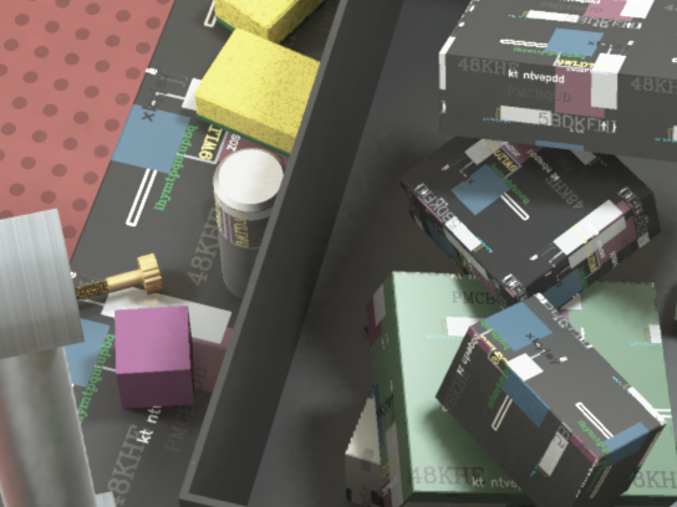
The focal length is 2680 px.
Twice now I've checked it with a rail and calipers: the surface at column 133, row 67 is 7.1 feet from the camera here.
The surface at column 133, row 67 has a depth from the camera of 7.1 feet.
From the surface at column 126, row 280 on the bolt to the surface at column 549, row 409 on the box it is 1 foot.
